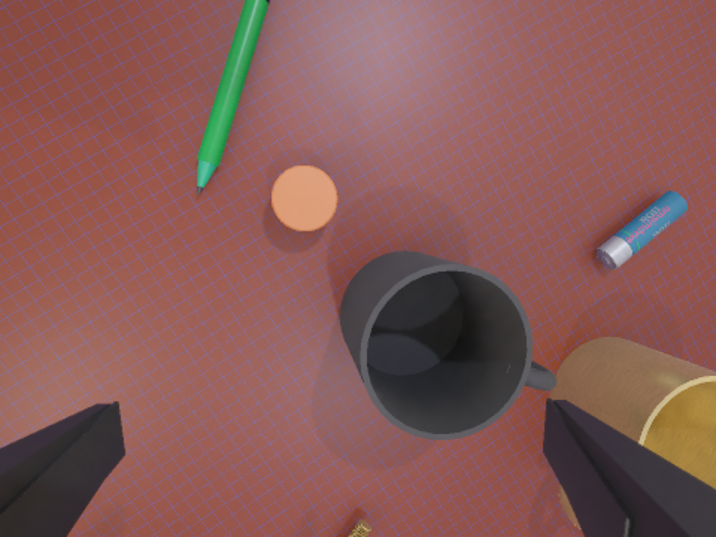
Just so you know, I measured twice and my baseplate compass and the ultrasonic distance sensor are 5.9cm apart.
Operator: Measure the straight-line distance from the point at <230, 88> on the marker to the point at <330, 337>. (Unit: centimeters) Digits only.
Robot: 16
